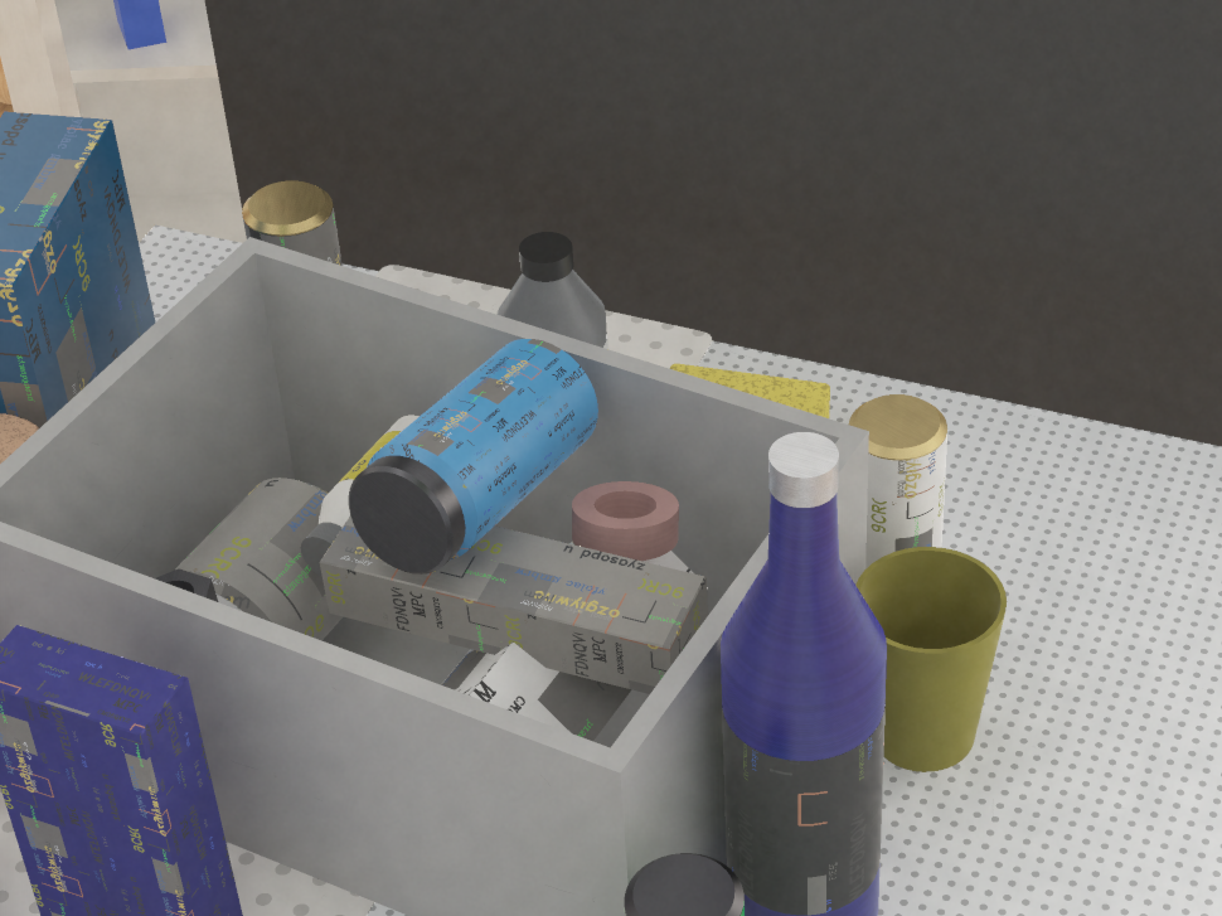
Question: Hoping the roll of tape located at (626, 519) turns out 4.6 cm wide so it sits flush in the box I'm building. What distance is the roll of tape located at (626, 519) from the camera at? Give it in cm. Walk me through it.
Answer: Actual size ~ 5.4 cm
Endpoints: (572, 520), (678, 520)
Size in the image = 678 - 572 = 106 px
Focal length ~ 2570 px
Distance = focal length * actual size / size in the image = 2570 * 5.4 / 106 = 130.9 cm
